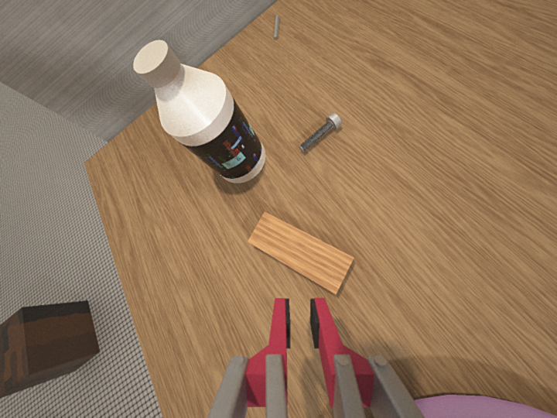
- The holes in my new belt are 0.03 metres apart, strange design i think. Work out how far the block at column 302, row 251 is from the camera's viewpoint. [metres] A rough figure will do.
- 0.22 metres
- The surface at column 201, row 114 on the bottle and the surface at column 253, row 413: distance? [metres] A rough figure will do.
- 0.28 metres
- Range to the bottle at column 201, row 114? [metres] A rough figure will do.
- 0.18 metres
